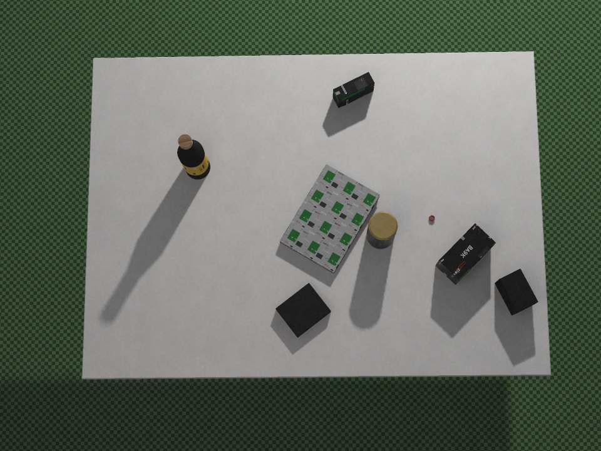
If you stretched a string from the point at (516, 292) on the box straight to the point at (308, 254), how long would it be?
0.48 m
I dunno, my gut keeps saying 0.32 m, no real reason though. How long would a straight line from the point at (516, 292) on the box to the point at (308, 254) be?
0.48 m
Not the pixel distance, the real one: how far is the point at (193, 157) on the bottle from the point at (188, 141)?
0.07 m
